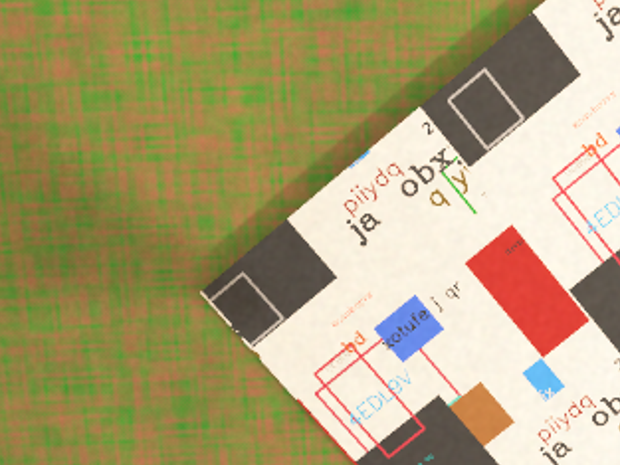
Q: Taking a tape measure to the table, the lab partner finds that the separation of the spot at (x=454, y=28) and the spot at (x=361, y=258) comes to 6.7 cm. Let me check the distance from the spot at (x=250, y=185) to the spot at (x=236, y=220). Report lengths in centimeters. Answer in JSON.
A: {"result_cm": 1.1}
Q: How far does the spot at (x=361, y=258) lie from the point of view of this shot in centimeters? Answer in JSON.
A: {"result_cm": 24.5}
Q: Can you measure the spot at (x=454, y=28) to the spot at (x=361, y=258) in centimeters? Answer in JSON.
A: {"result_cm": 6.7}
